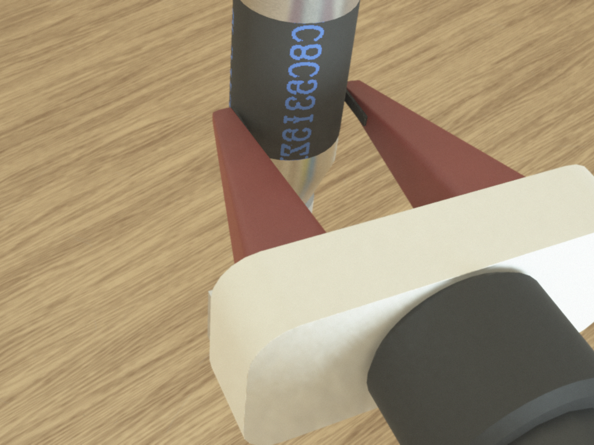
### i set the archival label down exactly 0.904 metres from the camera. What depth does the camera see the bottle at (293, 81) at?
~0.292 metres

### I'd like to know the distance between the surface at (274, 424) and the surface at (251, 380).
~0.028 metres

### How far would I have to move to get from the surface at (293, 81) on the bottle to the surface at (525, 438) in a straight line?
~0.139 metres

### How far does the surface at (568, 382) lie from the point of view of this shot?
~0.21 metres

